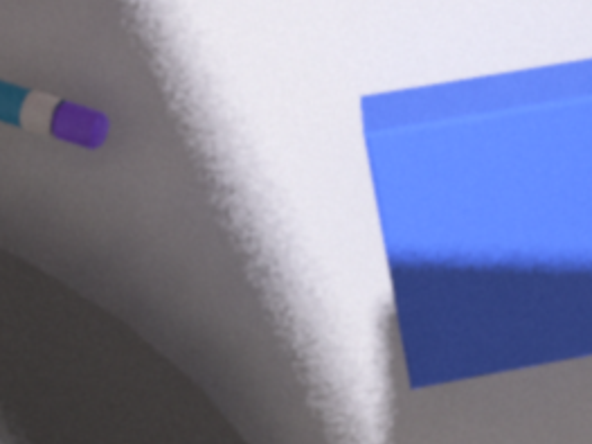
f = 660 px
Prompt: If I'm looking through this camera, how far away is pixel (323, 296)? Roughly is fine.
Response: 16 cm

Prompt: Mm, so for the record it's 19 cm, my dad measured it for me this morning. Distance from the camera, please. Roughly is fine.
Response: 19 cm

